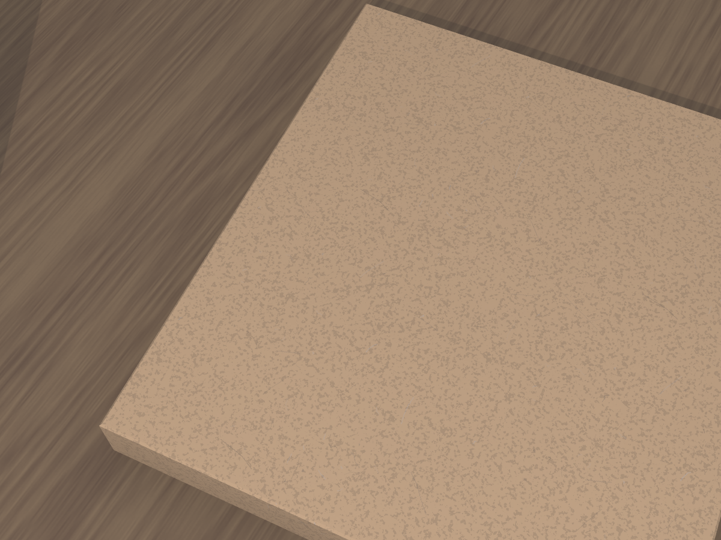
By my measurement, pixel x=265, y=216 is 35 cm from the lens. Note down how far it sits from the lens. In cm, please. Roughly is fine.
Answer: 35 cm.
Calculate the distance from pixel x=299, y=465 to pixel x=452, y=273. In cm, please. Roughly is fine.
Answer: 9 cm.
